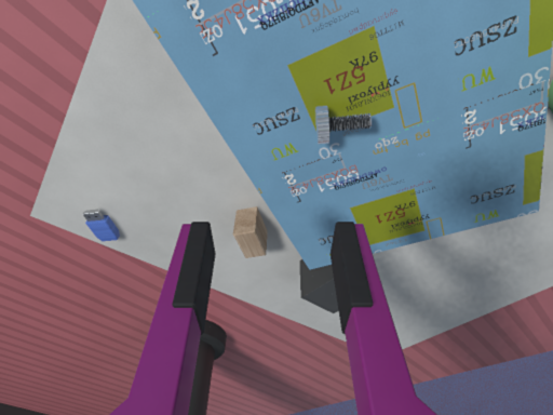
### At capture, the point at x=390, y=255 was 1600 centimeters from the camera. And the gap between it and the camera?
About 32.2 centimeters, going by the photo. Is 1600 centimeters a typo?

